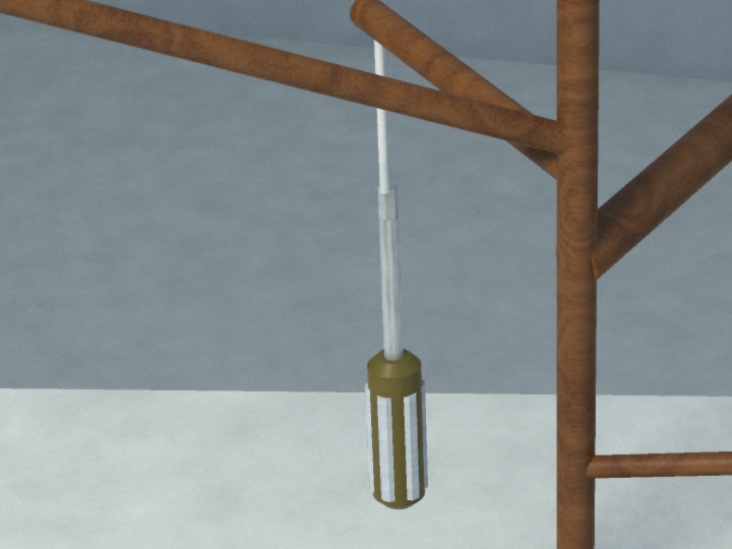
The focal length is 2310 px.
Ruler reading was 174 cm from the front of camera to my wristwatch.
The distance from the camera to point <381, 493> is 71 cm.
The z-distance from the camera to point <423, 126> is 323 cm.
